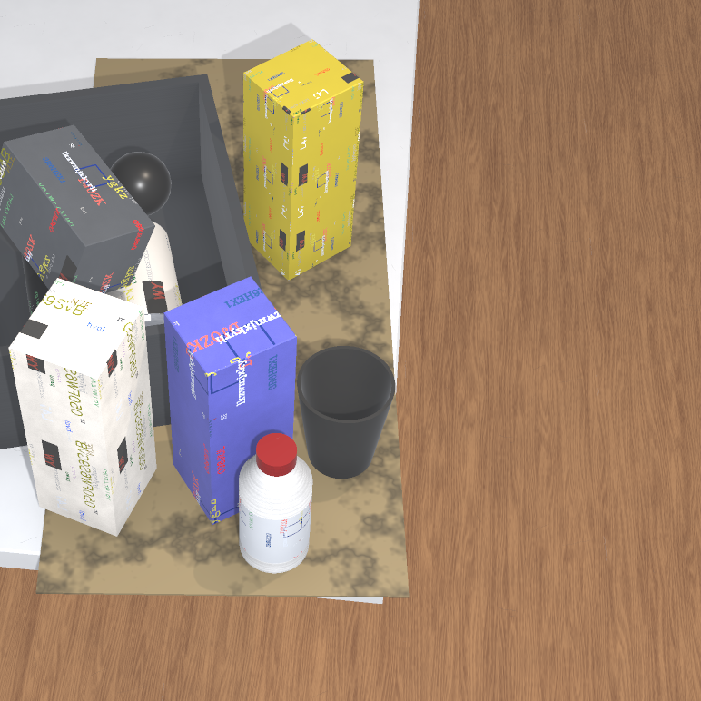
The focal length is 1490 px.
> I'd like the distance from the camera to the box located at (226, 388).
1074 millimetres
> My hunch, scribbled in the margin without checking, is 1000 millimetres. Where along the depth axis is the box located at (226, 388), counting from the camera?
1074 millimetres
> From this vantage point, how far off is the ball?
1282 millimetres
